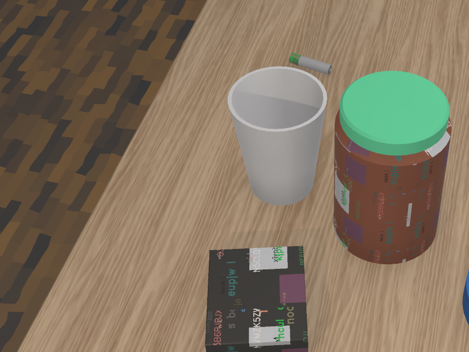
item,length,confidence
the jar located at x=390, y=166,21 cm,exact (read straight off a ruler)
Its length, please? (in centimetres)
21 cm
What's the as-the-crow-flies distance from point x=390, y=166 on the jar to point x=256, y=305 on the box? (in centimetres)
About 20 cm
